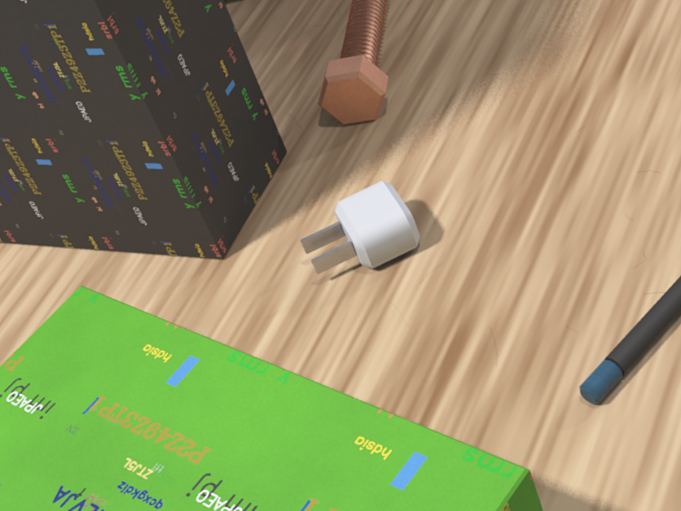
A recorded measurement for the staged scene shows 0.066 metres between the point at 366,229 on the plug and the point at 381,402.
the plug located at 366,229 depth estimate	0.441 metres
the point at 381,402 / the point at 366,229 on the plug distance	0.066 metres
